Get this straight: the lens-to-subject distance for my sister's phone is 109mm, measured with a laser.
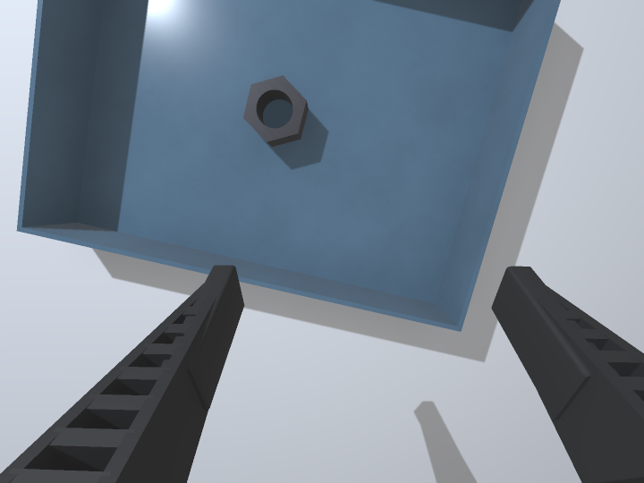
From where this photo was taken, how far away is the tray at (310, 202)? The tray at (310, 202) sits about 239mm away.
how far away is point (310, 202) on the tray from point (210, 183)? The distance is about 78mm.
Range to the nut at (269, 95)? It's about 217mm away.
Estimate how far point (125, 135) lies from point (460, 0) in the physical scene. Estimated: 259mm.
